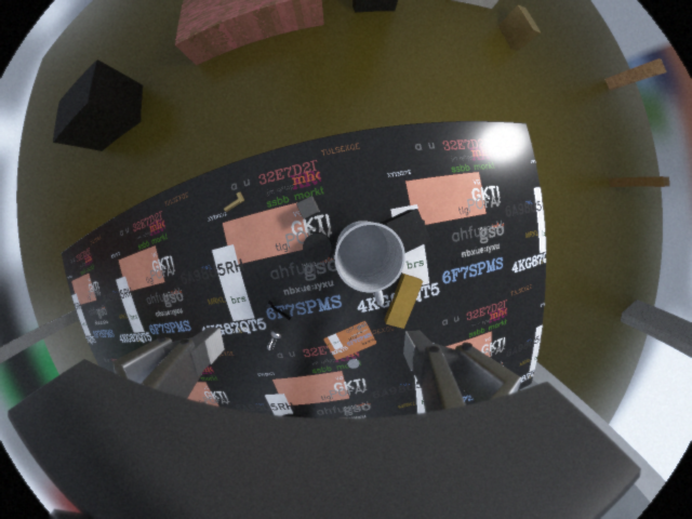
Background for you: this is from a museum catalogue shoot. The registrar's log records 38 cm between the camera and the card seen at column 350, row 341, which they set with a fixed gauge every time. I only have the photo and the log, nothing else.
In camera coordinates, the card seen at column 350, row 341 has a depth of 38 cm.
